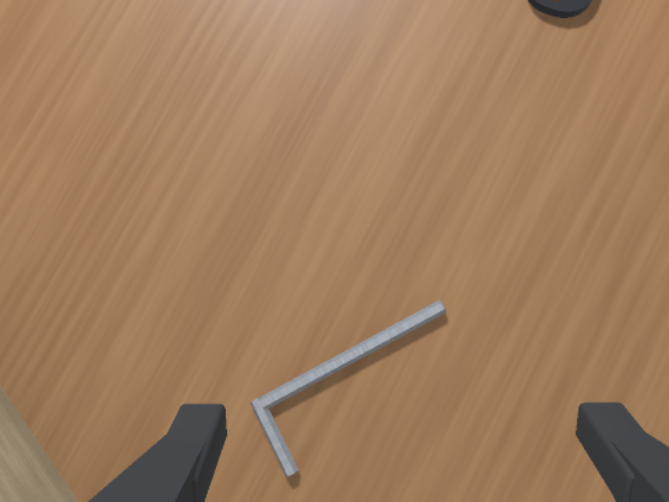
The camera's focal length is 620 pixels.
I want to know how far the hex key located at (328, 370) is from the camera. 18.3 cm or so.
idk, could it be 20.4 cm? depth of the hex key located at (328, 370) 18.3 cm from the camera.
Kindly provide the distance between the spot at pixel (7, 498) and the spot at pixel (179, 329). About 6.2 cm apart.
